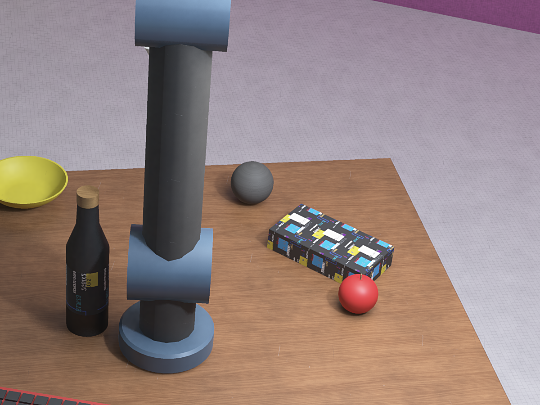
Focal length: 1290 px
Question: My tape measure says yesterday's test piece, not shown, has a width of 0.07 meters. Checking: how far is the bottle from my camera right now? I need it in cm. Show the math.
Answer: True size ~ 5.9 cm
Endpoints: (65, 261), (109, 261)
Size in pixels = 109 - 65 = 44 px
Depth = focal length * true size / size in pixels = 1290 * 5.9 / 44 = 173.0 cm
